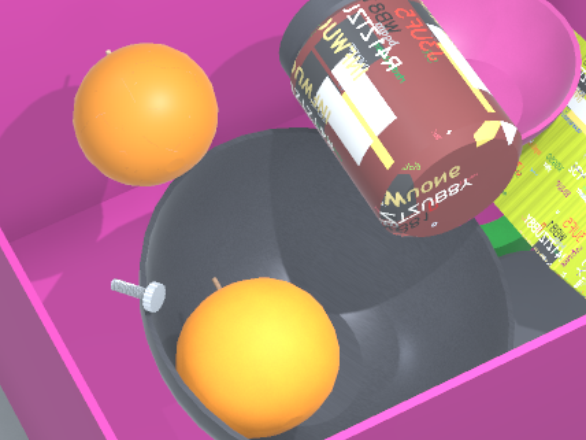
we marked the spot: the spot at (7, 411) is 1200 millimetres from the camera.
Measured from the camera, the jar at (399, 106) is 1047 millimetres away.
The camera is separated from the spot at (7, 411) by 1200 millimetres.
